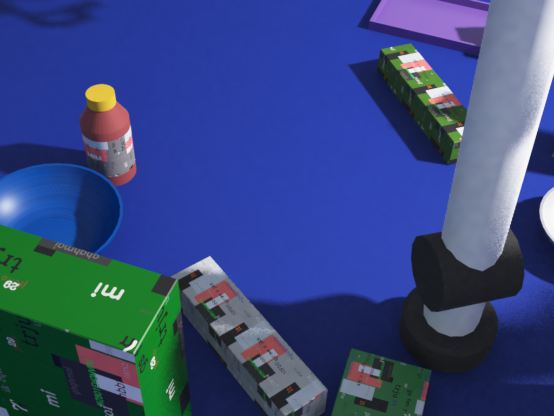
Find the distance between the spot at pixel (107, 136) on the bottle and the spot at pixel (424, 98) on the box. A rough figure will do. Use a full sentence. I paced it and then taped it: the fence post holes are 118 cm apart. The direct distance between the spot at pixel (107, 136) on the bottle and the spot at pixel (424, 98) on the box works out to 38 cm.
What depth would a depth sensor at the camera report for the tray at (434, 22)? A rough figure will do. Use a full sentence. The distance between the lens and the tray at (434, 22) is 113 cm.
